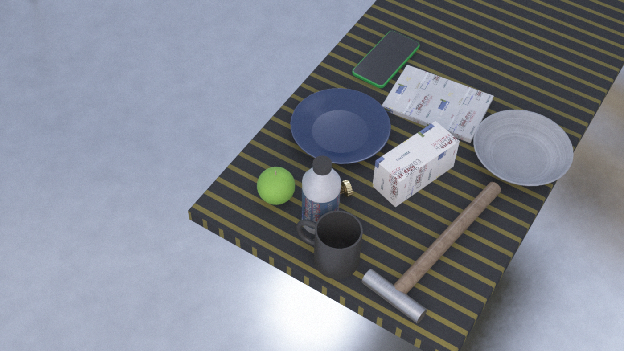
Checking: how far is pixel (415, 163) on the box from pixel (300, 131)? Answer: 0.8 feet
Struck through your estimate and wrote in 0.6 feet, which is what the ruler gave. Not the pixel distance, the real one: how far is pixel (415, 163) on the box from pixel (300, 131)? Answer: 0.6 feet
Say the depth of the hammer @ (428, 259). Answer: 3.5 feet
